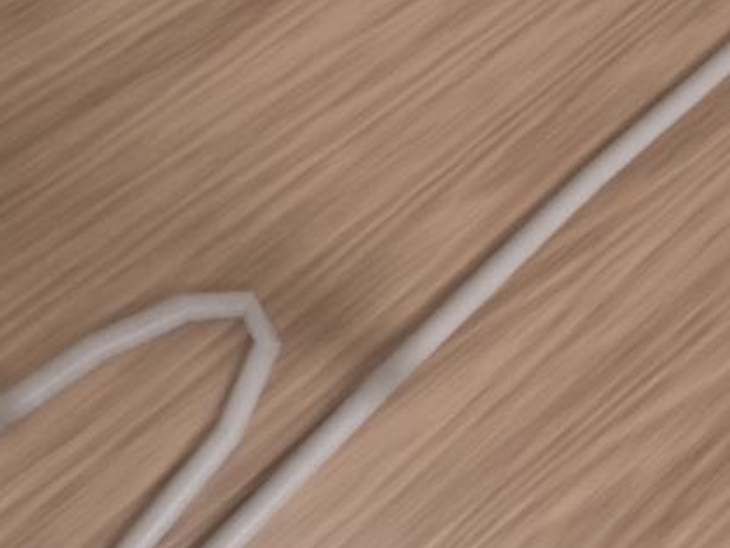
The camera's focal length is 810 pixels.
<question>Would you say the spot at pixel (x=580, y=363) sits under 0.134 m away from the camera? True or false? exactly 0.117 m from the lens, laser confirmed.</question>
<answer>True</answer>
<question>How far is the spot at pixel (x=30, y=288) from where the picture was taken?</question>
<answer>0.102 m</answer>
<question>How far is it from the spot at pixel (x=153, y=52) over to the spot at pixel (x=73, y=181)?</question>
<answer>0.021 m</answer>
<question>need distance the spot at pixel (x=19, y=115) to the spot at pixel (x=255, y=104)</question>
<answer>0.03 m</answer>
